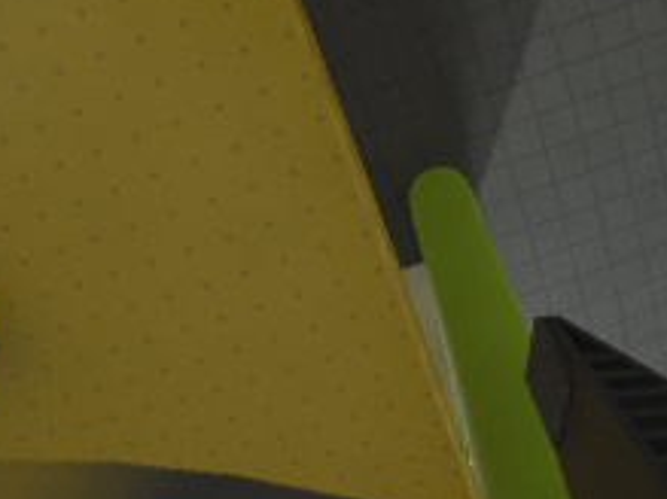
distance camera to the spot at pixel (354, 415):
32 cm
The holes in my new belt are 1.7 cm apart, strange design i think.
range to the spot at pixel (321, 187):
28 cm
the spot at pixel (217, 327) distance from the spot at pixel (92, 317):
5 cm
